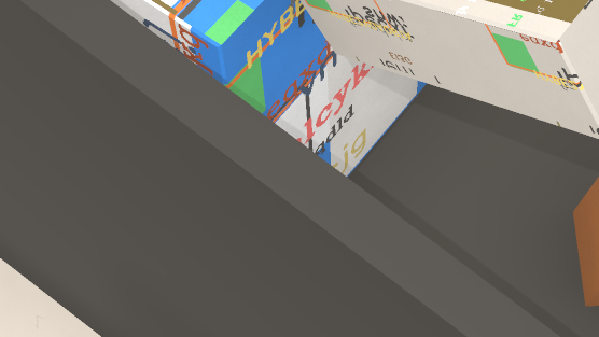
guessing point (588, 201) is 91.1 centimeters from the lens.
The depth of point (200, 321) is 41.6 centimeters.
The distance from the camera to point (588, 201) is 52.6 centimeters.
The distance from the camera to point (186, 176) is 33.1 centimeters.
